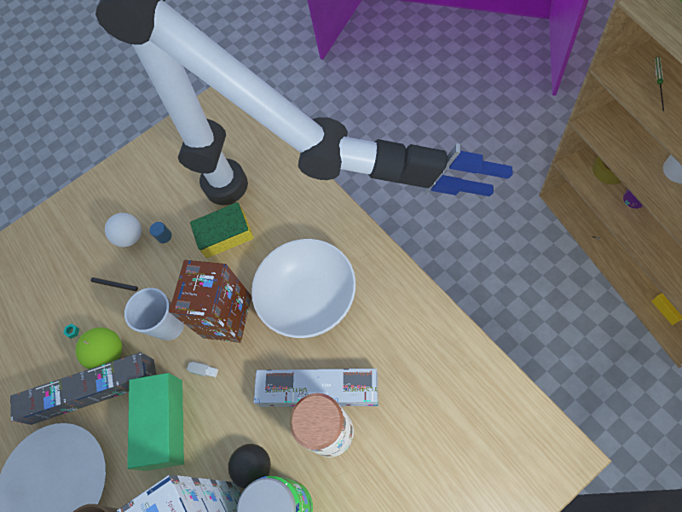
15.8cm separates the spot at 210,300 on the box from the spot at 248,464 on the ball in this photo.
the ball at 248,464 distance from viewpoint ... 51.4cm
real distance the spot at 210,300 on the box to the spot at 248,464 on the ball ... 15.8cm
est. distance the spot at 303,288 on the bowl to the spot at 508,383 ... 24cm
